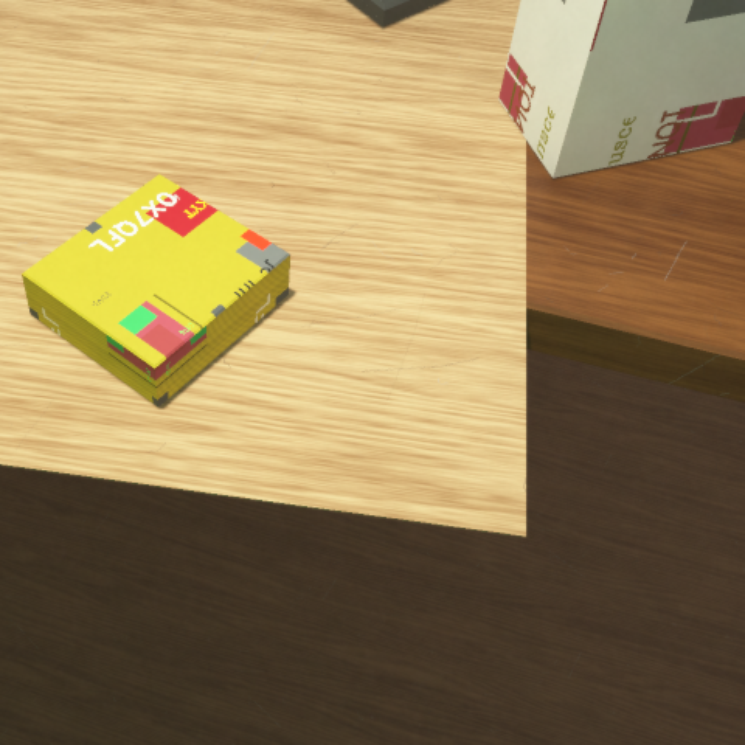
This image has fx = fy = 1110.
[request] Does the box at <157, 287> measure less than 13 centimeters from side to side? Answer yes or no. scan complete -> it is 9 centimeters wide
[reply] Yes
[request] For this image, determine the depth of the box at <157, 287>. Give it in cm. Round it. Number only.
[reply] 48
